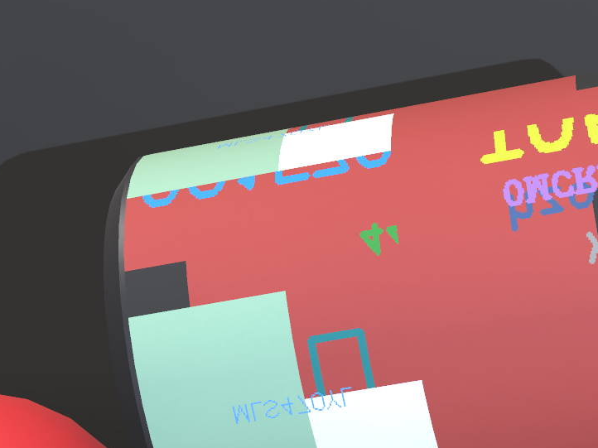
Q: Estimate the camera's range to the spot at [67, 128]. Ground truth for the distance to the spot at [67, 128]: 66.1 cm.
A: The spot at [67, 128] is at a depth of 66.1 cm.
